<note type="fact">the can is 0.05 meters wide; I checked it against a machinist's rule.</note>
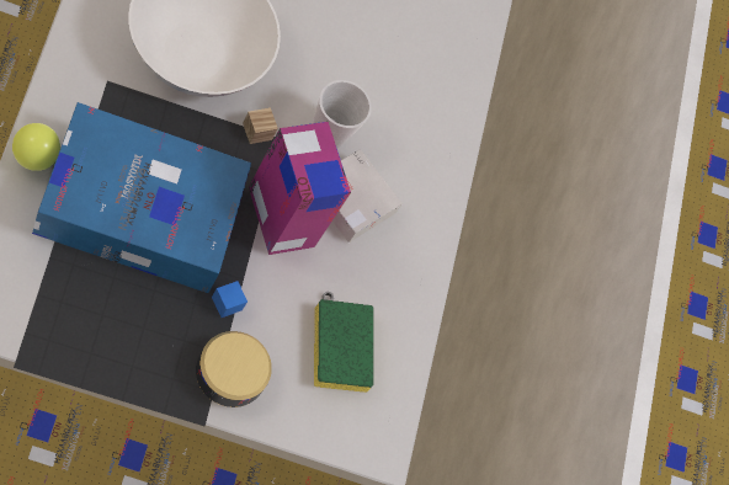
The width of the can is 0.05 meters.
